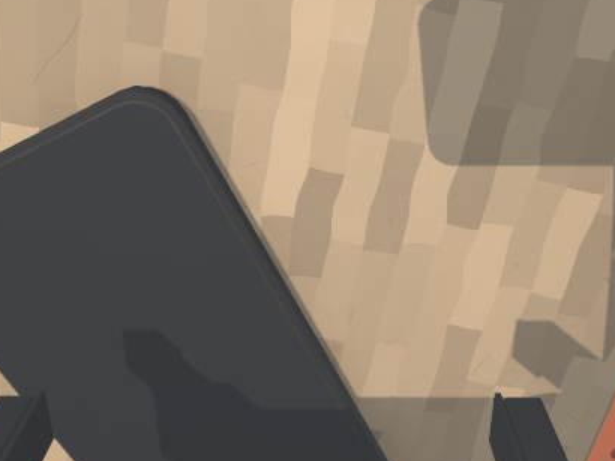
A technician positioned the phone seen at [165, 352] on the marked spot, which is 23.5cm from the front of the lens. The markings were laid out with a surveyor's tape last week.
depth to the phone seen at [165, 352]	23.5cm
